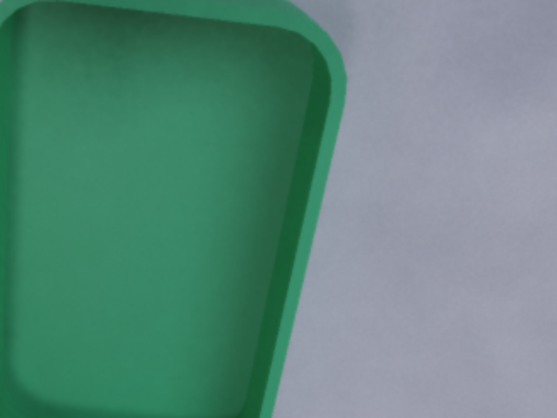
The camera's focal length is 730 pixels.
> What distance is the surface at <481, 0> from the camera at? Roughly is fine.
18 centimetres
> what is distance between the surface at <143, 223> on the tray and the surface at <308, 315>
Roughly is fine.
5 centimetres
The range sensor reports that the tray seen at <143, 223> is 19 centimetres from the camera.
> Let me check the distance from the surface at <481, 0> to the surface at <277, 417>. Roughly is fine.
13 centimetres
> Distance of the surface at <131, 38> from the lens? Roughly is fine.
17 centimetres
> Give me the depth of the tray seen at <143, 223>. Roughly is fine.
19 centimetres
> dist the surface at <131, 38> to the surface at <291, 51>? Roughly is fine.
4 centimetres
